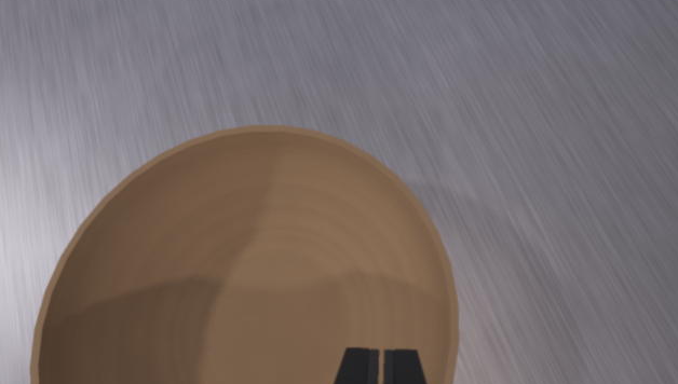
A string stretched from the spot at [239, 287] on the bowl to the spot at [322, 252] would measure 4 cm.
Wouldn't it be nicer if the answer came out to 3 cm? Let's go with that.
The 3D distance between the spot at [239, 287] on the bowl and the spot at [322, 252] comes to 4 cm.
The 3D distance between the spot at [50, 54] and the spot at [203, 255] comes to 16 cm.
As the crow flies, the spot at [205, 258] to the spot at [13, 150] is 13 cm.
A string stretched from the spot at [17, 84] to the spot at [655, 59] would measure 35 cm.
